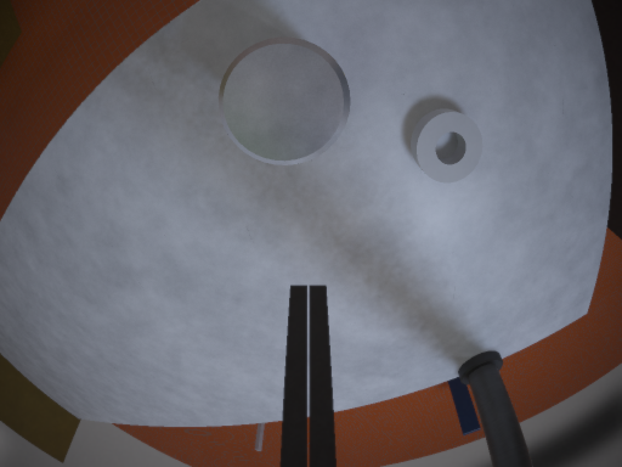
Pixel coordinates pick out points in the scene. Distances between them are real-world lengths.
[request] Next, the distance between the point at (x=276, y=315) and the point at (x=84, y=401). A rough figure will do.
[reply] Going straight from the point at (x=276, y=315) to the point at (x=84, y=401) covers 91 cm.
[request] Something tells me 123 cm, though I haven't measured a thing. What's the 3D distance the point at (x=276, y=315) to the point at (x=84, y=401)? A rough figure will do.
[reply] The straight-line distance between the point at (x=276, y=315) and the point at (x=84, y=401) is 91 cm.
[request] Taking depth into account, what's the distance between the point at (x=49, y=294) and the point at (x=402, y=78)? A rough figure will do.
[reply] The vector from the point at (x=49, y=294) to the point at (x=402, y=78) has a length of 66 cm.
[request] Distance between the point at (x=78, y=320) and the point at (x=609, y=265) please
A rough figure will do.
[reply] From the point at (x=78, y=320) to the point at (x=609, y=265) it is 276 cm.
